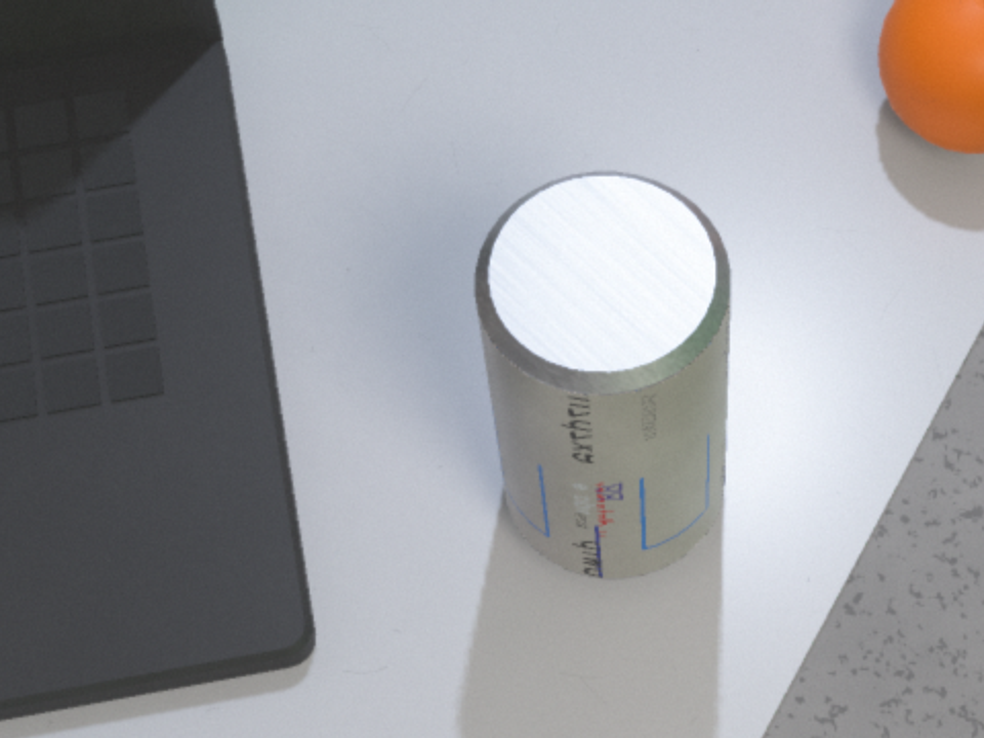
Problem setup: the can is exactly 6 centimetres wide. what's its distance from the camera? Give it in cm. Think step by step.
Real size: about 6.0 cm (your figure)
Edges: (488, 375), (726, 375)
Size in the image = 726 - 488 = 238 px
Focal length: about 2480 px
Distance = focal length * real size / size in the image = 2480 * 6.0 / 238 = 62.5 cm
